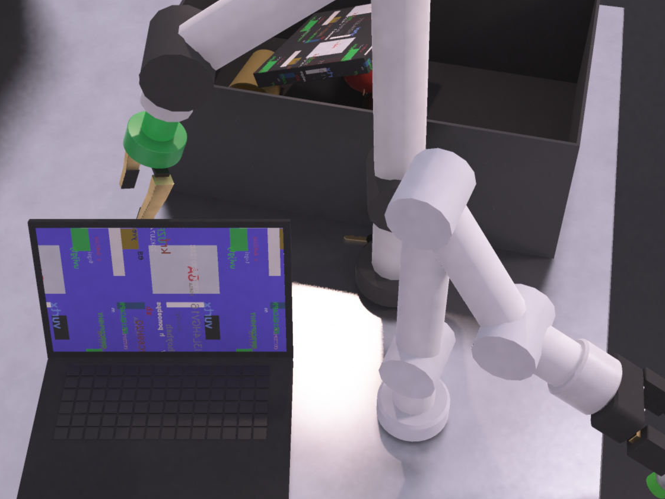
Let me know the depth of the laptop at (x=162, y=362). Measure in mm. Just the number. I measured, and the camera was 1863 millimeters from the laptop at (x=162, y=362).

1863

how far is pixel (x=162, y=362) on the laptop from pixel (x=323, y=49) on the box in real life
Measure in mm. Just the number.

715

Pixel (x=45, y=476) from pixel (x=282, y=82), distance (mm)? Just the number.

896

